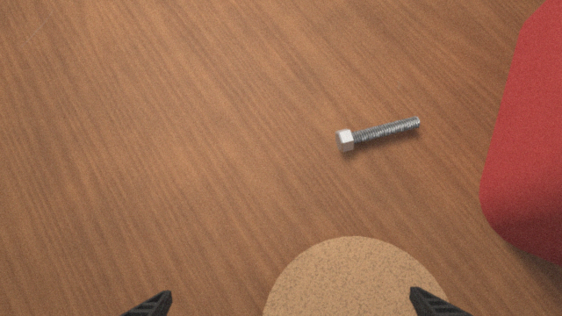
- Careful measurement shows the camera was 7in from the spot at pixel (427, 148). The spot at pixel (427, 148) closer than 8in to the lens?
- Yes.
